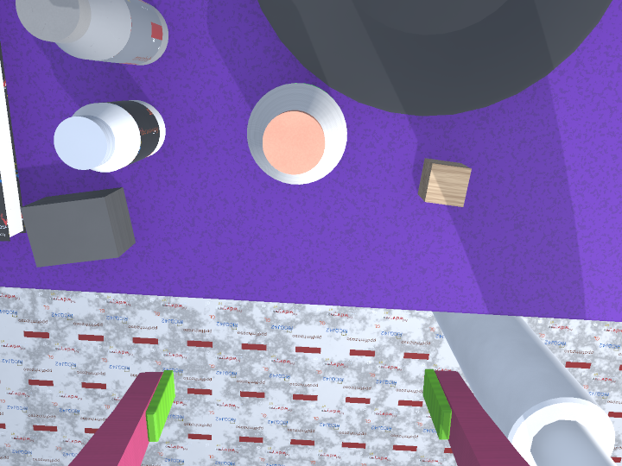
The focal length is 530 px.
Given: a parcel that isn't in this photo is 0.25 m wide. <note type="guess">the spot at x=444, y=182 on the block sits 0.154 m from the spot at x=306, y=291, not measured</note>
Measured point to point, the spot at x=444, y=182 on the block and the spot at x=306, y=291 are 0.138 m apart.
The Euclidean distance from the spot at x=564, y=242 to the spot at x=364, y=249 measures 0.155 m.
